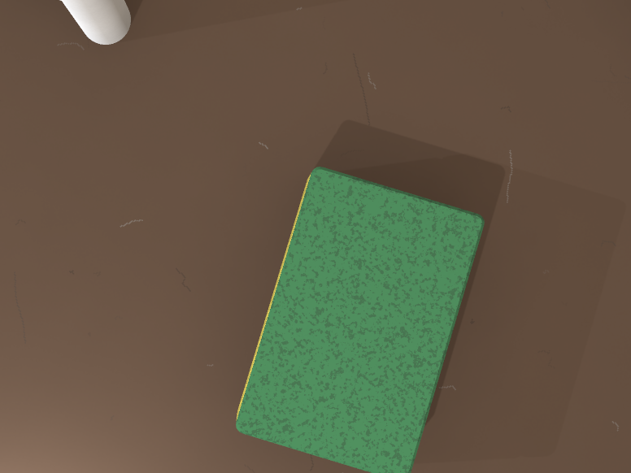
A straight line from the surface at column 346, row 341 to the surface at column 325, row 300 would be 1.6 centimetres long.
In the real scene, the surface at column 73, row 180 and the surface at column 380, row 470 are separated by 15.4 centimetres, point to point.
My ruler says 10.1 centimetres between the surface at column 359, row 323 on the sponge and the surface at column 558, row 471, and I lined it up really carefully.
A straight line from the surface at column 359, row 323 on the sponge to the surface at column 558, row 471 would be 10.1 centimetres long.
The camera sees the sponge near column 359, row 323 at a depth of 43.2 centimetres.
